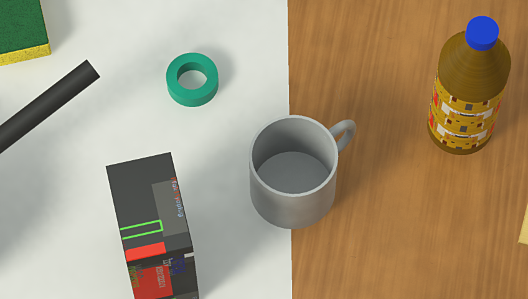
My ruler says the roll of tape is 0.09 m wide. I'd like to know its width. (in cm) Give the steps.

True size ~ 9.0 cm (your figure)
So the width is 9.0 cm.
